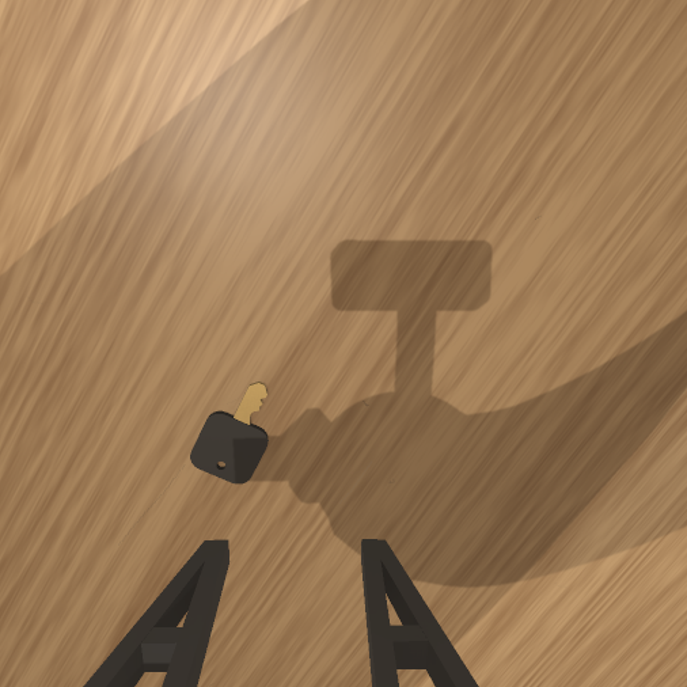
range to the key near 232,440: 0.228 m
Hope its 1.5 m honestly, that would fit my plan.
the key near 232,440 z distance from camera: 0.228 m
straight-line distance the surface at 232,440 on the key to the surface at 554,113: 0.177 m
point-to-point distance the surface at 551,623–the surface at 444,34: 0.264 m
